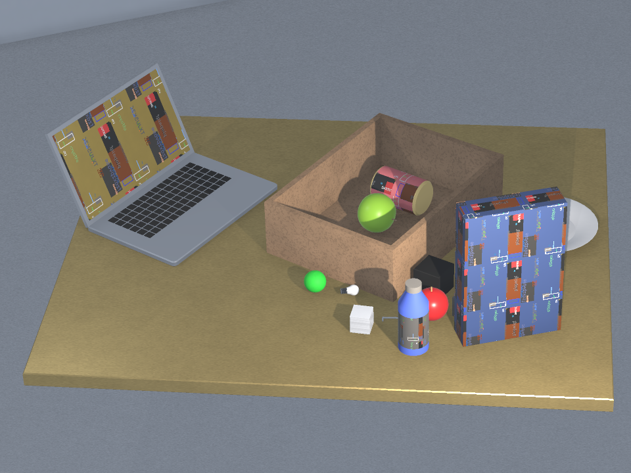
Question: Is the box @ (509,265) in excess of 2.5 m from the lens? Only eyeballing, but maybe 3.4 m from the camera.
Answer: yes

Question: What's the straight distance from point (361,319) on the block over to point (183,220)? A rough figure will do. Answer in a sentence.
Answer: Measured point to point, point (361,319) on the block and point (183,220) are 0.5 m apart.

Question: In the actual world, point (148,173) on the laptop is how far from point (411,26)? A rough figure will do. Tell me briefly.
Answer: Straight-line distance, point (148,173) on the laptop to point (411,26): 2.1 m.

